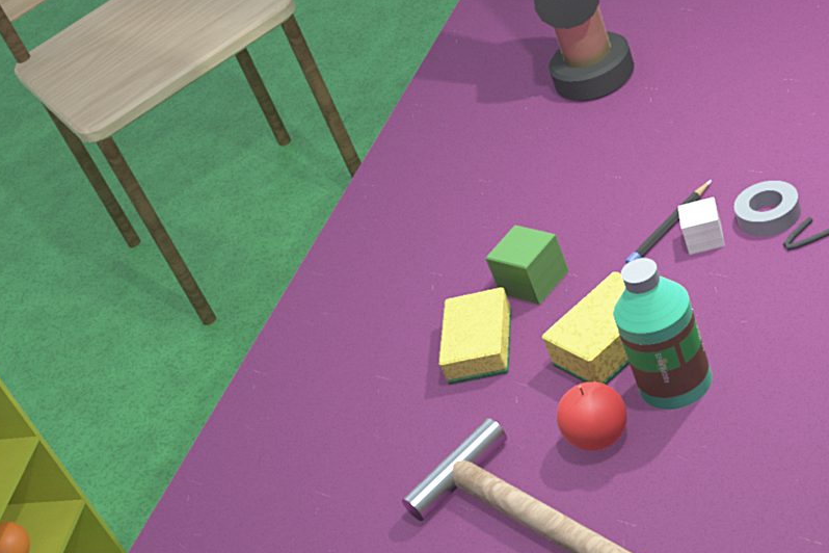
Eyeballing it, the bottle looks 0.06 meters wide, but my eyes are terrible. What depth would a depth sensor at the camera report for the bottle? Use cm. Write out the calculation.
Physical span: about 6.3 cm
Opposite edges: (623, 345), (695, 321)
Span in pixels = sqrt((695 - 623)^2 + (345 - 321)^2) = 76 px
Focal length: about 1510 px
Depth = focal length * physical span / span in pixels = 1510 * 6.3 / 76 = 125.2 cm
